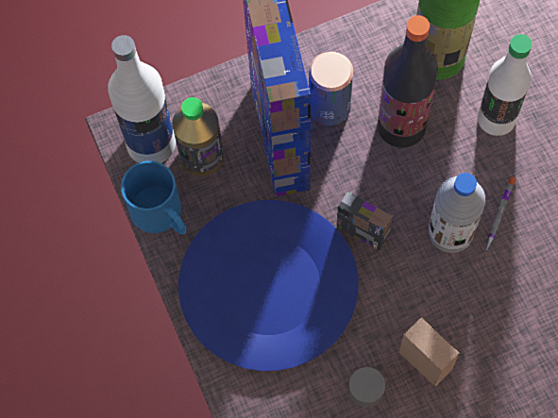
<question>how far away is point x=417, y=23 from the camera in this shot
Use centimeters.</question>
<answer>158 centimeters.</answer>
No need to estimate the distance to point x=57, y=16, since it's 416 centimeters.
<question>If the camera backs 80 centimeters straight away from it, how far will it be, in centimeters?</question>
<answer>496 centimeters.</answer>
